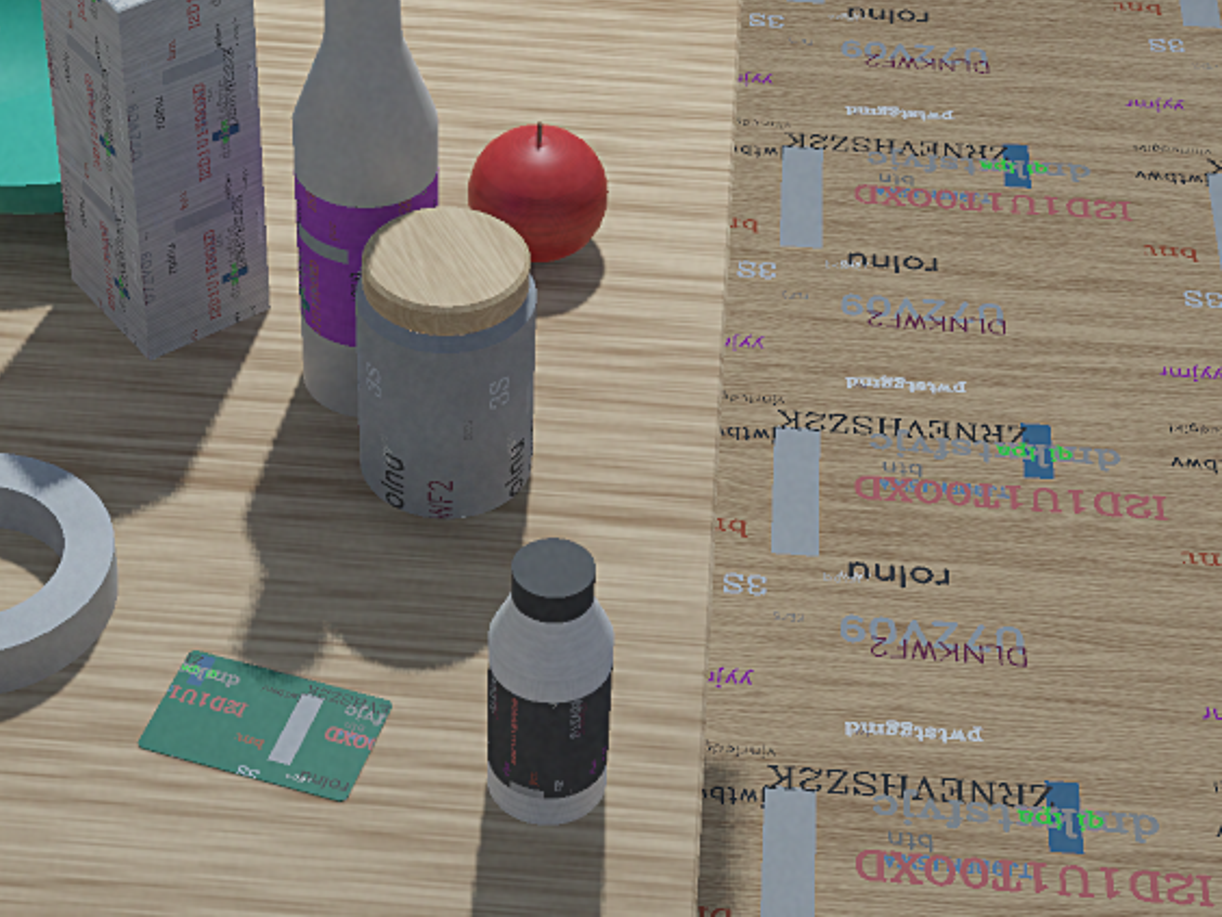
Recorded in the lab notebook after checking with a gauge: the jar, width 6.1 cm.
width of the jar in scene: 6.1 cm
